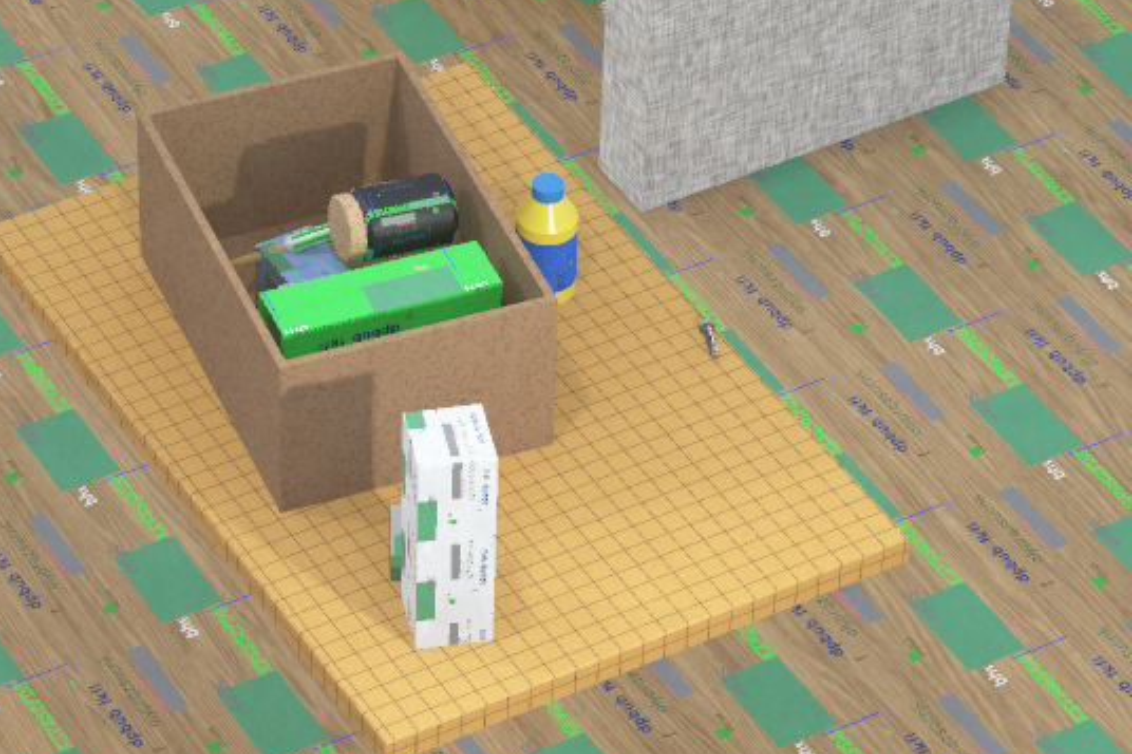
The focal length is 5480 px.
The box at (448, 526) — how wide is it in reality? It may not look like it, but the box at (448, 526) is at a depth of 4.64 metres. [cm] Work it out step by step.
Distance ≈ 464.0 cm (your figure)
Edge pixels: (402, 525), (495, 525)
Size in pixels = 495 − 402 = 93 px
Physical size = distance × size in pixels ÷ focal length = 464.0 × 93 ÷ 5480 = 7.9 cm
